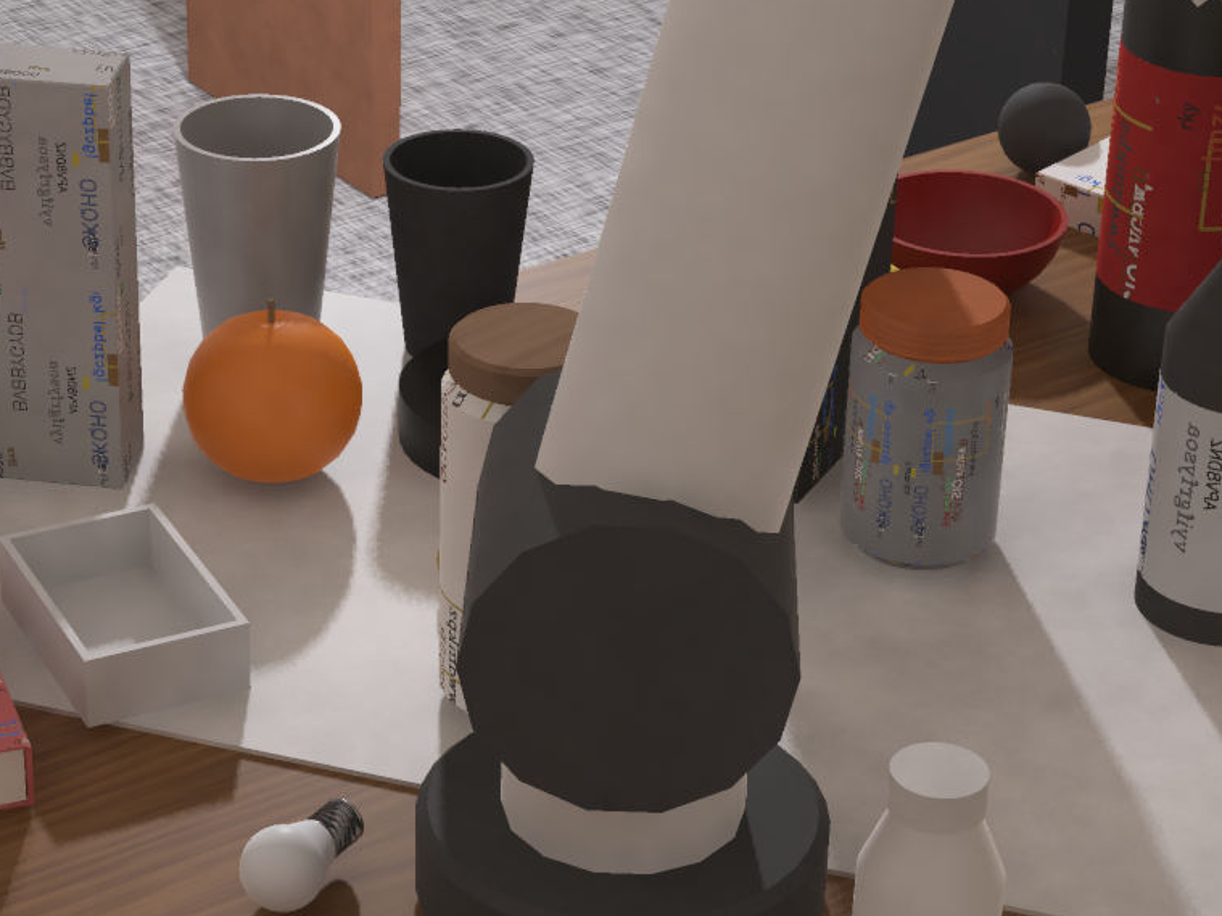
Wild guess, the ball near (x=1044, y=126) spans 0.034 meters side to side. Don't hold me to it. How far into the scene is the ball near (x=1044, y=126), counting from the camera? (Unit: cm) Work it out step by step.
Physical span ≈ 4.5 cm
Edge pixels: (1002, 144), (1084, 103)
Apparent span = √((1084 − 1002)² + (144 − 103)²) = 92 px
Focal length ≈ 3440 px
Depth = focal length × physical span / apparent span = 3440 × 4.5 / 92 = 168.3 cm
